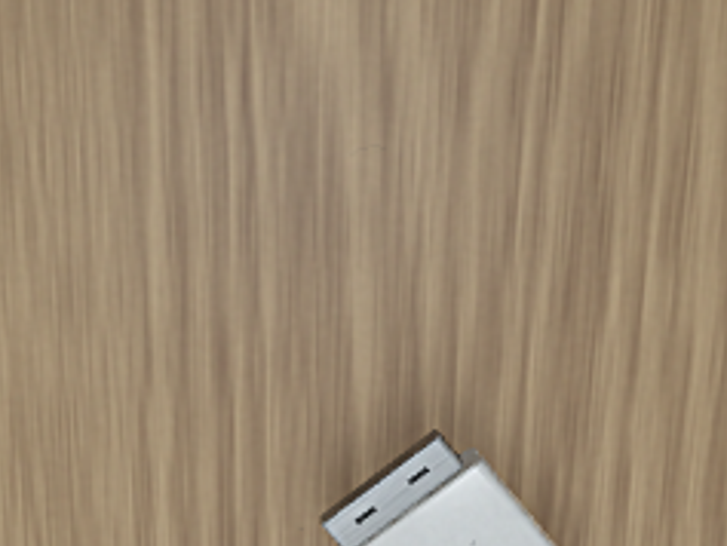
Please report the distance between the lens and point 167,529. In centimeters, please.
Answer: I'd say 23 centimeters.
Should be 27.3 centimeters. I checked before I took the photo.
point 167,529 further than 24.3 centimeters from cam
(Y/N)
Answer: Y
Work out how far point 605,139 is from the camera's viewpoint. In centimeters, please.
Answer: That's 26.1 centimeters.
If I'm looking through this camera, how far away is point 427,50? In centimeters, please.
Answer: It's 25.3 centimeters away.
